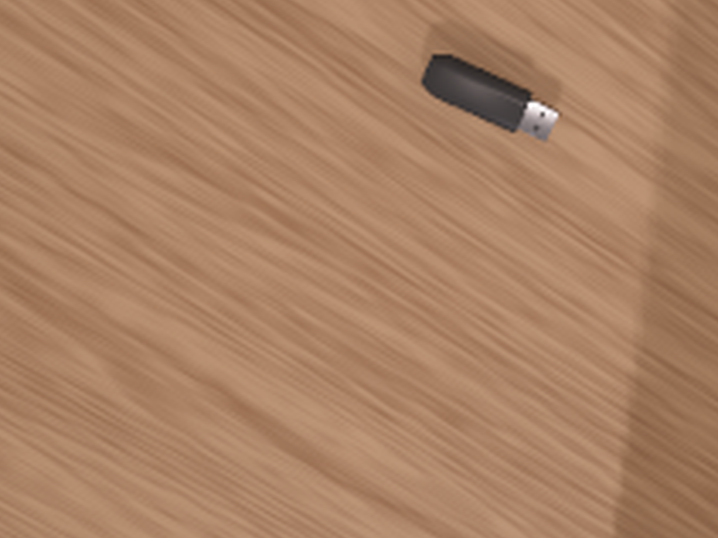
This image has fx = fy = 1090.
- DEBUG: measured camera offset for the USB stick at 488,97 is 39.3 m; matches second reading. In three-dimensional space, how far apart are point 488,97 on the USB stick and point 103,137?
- That's roughly 14.9 centimeters.
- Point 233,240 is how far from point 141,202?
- They're about 3.8 centimeters apart.
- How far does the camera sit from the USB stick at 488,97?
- Roughly 39.3 centimeters. The 39.3 m figure must have the wrong number or unit.
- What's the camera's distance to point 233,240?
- I'd estimate 44 centimeters.
